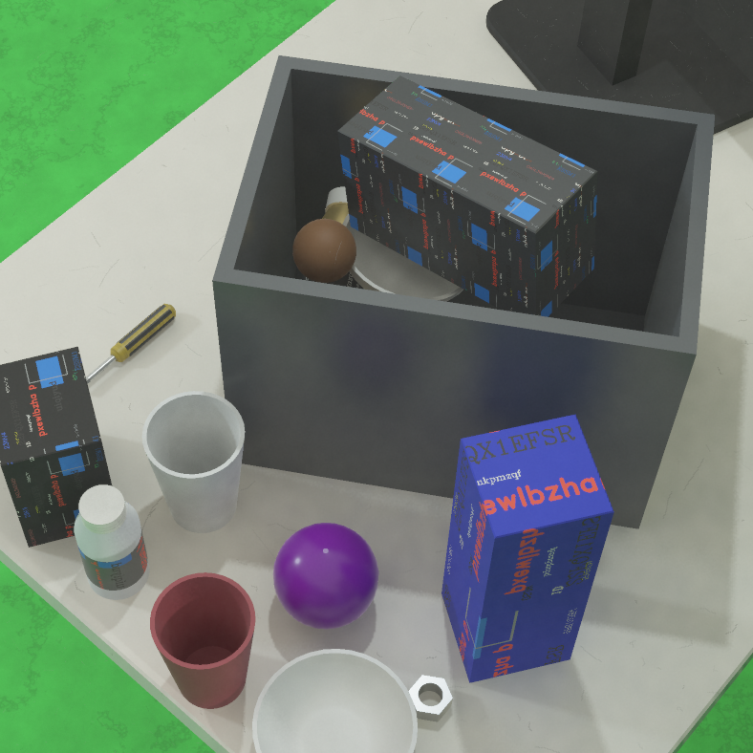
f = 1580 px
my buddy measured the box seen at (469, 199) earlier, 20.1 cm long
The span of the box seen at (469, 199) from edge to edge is 11.8 cm.
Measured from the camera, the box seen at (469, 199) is 106.3 cm away.
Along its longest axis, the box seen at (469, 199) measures 20.1 cm.
